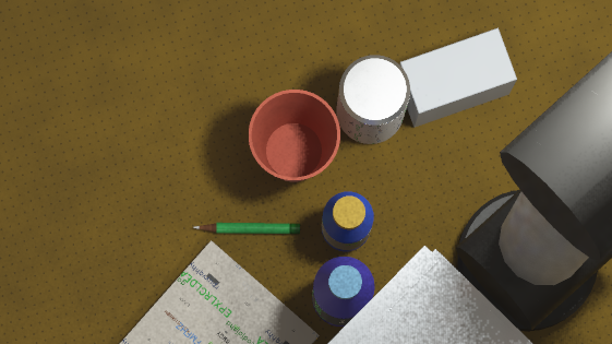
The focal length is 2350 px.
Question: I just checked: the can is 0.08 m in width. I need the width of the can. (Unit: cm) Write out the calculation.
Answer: True span = 8.0 cm, as given
No estimate is needed, so the answer is 8.0 cm.
